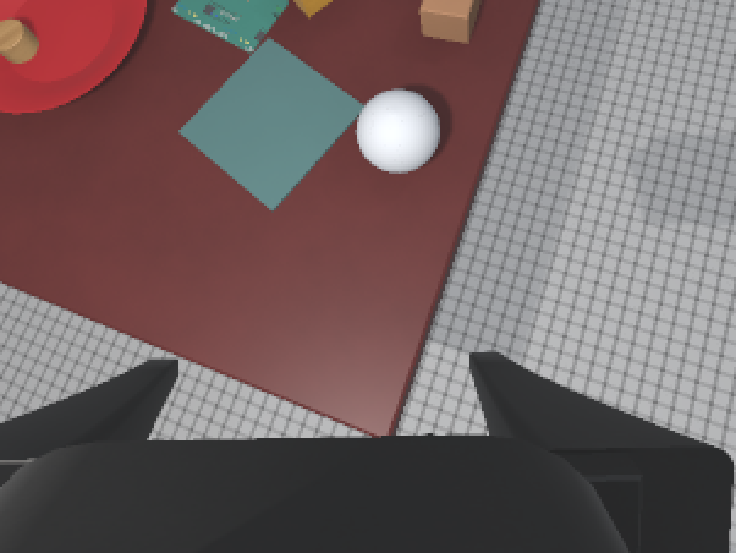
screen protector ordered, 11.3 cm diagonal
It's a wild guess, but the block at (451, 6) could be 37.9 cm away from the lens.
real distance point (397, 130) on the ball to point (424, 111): 2.3 cm
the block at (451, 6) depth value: 46.3 cm
